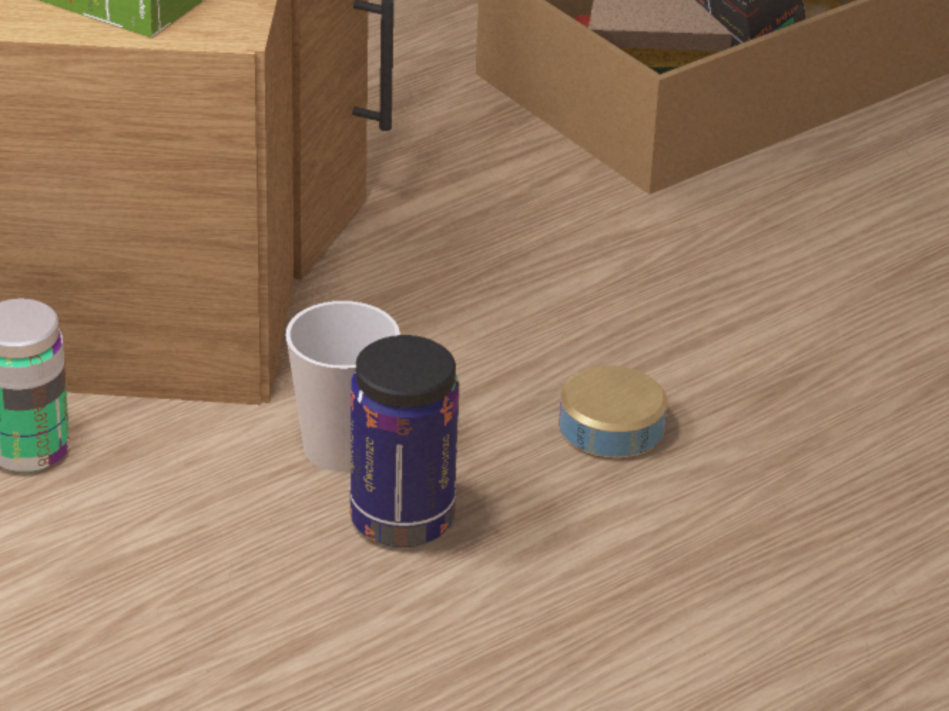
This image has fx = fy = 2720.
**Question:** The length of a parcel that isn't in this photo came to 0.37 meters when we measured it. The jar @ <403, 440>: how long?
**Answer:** roughly 0.16 meters

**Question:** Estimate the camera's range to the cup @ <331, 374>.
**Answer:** roughly 2.07 meters

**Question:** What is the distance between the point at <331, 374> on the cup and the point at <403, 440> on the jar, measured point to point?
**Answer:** roughly 0.1 meters

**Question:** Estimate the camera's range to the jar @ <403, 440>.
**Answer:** roughly 2 meters

